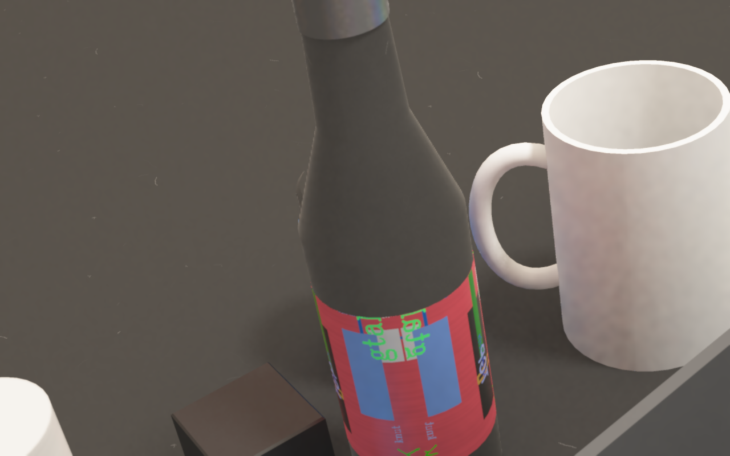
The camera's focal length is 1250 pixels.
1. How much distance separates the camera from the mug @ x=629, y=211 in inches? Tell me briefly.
20 inches, roughly.
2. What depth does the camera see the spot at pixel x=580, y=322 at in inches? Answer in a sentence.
Its depth is about 22 inches.
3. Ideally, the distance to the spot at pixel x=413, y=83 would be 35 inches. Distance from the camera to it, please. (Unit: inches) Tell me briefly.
Somewhere near 32 inches.
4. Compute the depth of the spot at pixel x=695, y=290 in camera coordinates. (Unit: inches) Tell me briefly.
21 inches.
